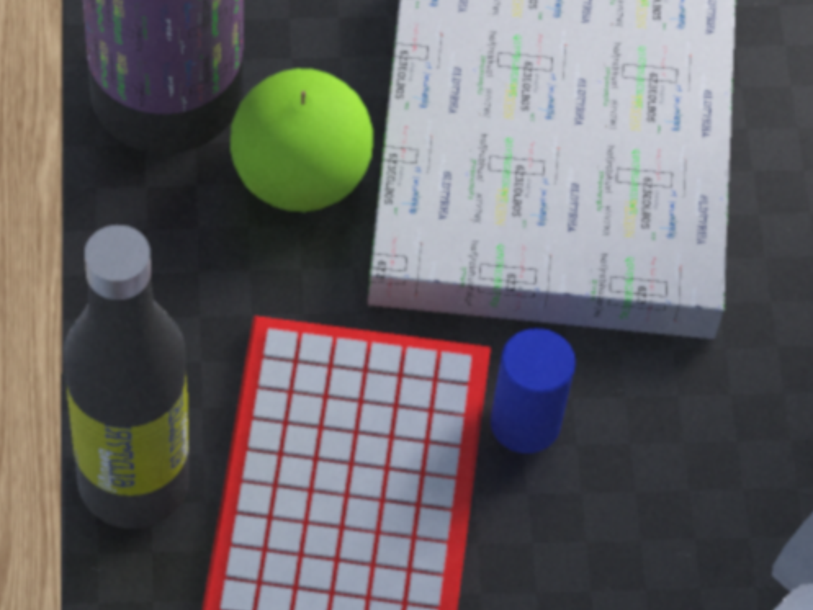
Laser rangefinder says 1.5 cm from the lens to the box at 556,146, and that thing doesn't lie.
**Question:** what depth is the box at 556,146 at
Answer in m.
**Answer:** It looks closer to 1.5 m, so I'd double-check that 1.5 cm.

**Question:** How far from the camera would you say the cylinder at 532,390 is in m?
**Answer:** 1.39 m, roughly.

